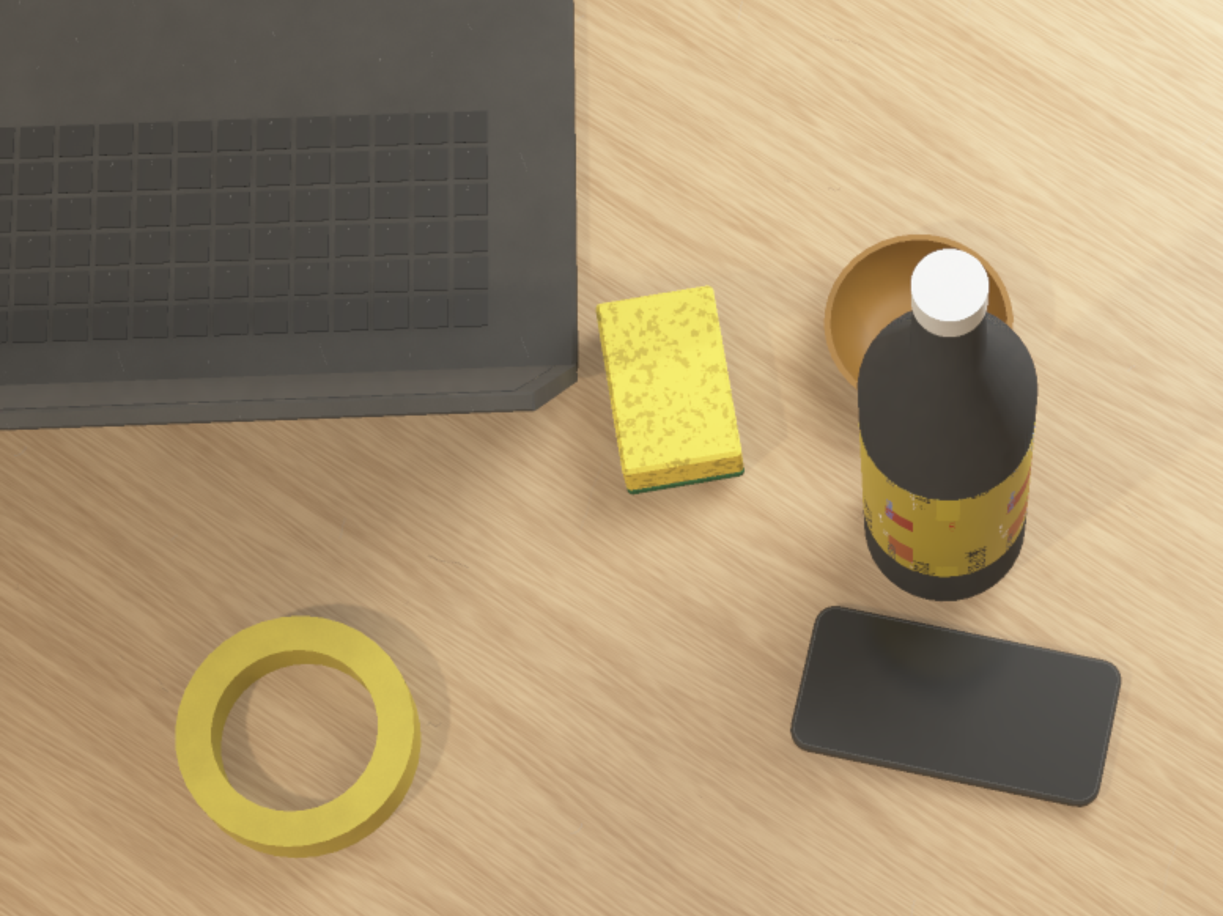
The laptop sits 1.67m from the camera.
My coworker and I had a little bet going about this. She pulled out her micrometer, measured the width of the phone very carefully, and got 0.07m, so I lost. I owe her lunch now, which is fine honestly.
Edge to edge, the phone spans 0.07m.
